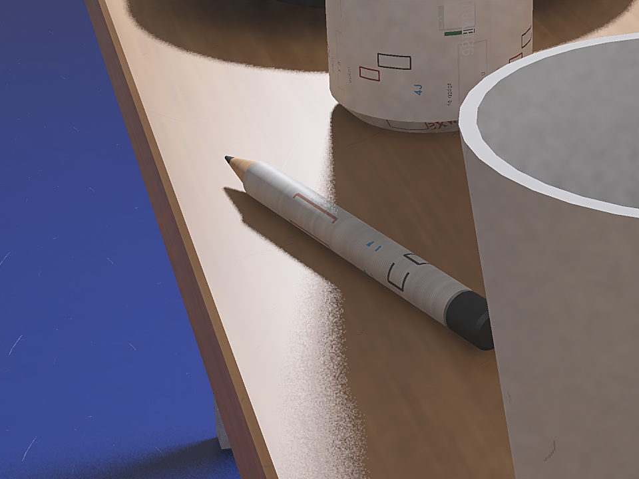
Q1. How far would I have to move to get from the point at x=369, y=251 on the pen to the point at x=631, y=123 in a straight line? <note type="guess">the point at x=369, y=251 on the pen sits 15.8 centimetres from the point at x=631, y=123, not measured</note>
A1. about 12.6 centimetres

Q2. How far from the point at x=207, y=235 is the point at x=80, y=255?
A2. about 214 centimetres

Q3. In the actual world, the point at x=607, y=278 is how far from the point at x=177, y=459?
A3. about 185.1 centimetres

